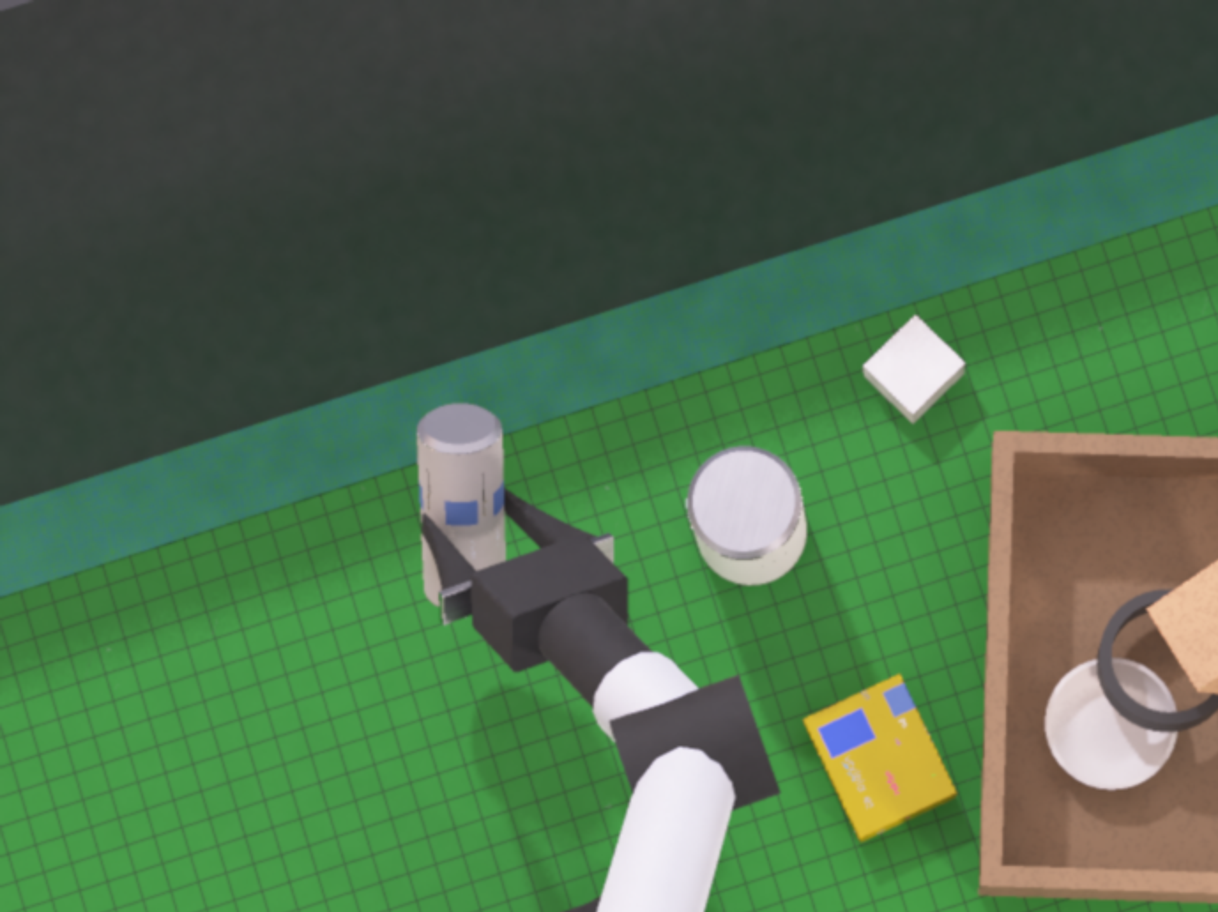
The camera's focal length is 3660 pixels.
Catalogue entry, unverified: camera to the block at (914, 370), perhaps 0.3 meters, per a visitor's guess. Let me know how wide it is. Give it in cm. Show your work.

Depth ≈ 246.1 cm
Edges: (886, 396), (941, 341)
Size in the image = sqrt((941 - 886)^2 + (396 - 341)^2) = 78 px
Physical size = depth * size in the image / focal length = 246.1 * 78 / 3660 = 5.2 cm
